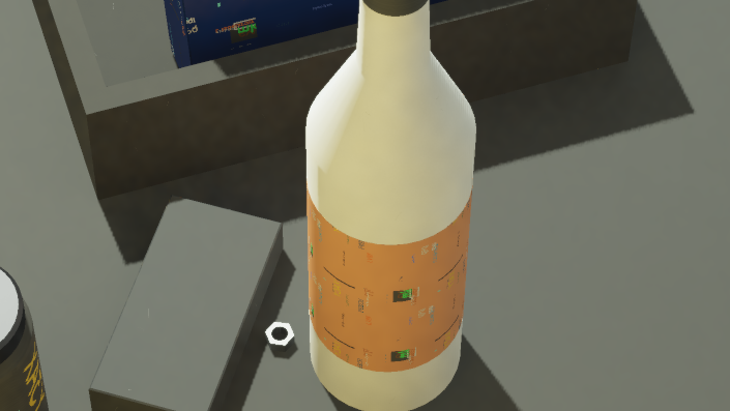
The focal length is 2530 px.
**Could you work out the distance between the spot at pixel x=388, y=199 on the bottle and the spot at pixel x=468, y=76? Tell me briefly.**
About 25.6 centimeters apart.

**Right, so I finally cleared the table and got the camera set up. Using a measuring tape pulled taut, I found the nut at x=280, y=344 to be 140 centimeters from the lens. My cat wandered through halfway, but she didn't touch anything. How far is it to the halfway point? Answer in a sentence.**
That comes to 70 centimeters.

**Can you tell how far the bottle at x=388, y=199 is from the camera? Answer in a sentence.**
The depth is 121.7 centimeters.

